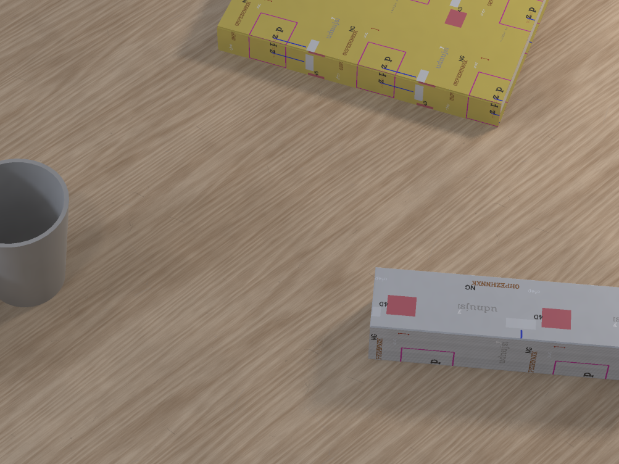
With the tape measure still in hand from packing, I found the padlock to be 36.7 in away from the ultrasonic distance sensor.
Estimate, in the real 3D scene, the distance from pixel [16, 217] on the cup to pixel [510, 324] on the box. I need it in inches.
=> 13.3 in
